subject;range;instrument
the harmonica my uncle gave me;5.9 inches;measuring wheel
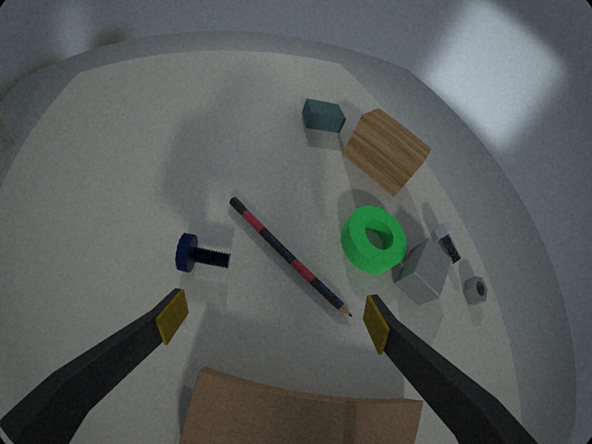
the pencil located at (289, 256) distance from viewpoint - 7.2 inches.
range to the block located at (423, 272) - 7 inches.
